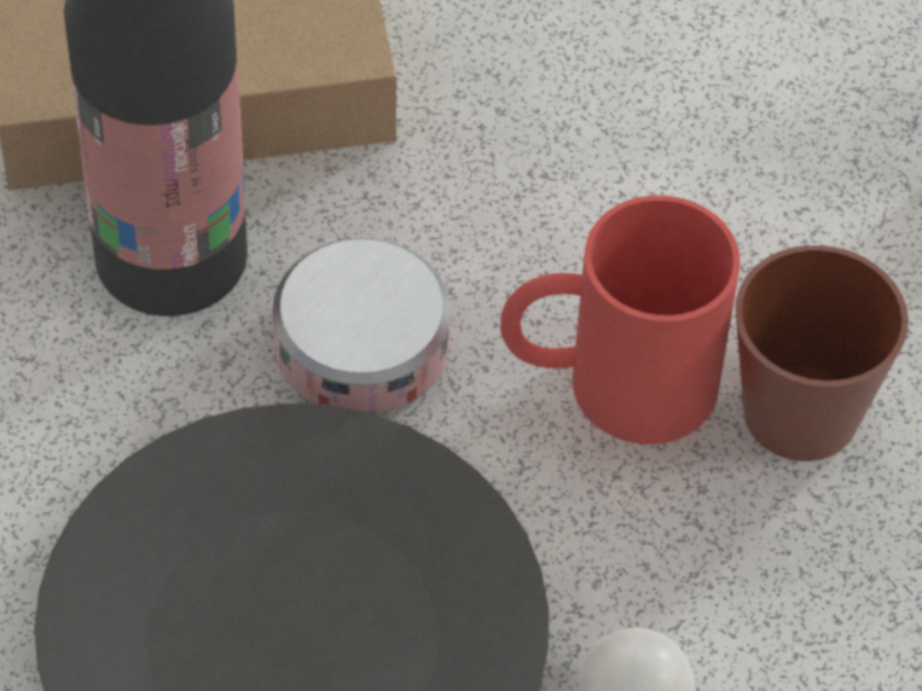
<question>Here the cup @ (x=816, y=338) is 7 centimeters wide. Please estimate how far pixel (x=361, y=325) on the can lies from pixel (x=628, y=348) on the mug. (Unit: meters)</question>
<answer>about 0.13 m</answer>
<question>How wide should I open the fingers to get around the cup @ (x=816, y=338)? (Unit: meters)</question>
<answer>0.07 m</answer>
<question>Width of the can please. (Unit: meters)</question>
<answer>about 0.08 m</answer>
